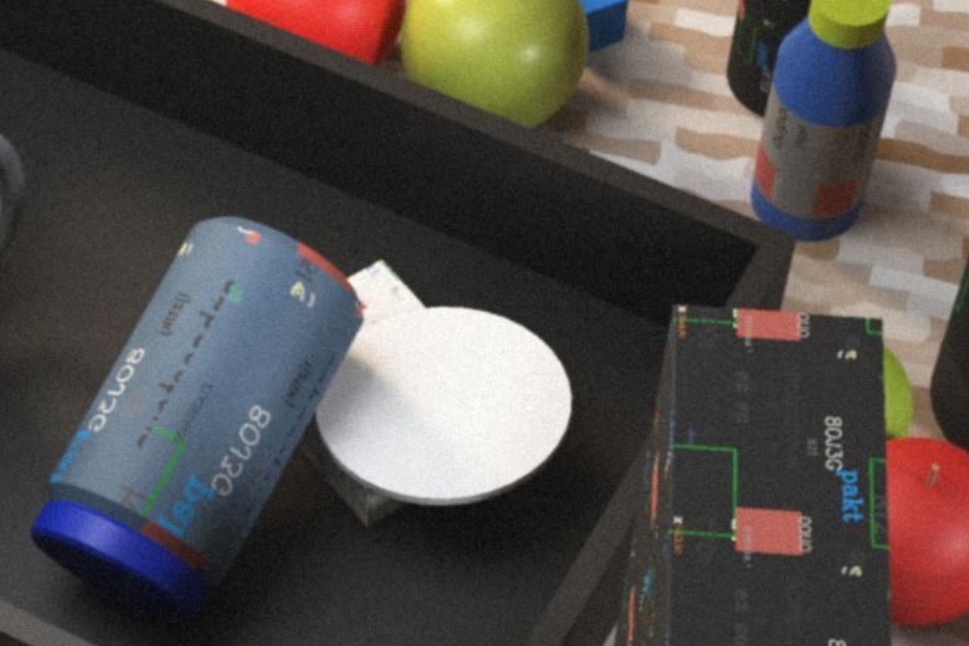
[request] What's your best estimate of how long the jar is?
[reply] 150 mm
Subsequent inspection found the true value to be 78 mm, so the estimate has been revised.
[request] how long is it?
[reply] 78 mm
